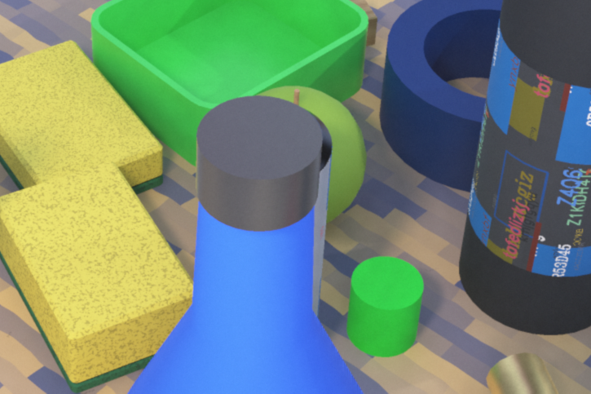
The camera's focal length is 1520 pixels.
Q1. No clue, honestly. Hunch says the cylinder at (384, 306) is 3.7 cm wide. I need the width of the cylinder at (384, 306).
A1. The true width of the cylinder at (384, 306) is 3.2 cm.

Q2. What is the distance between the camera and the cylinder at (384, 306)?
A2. Measured from the camera, the cylinder at (384, 306) is 67.9 cm away.

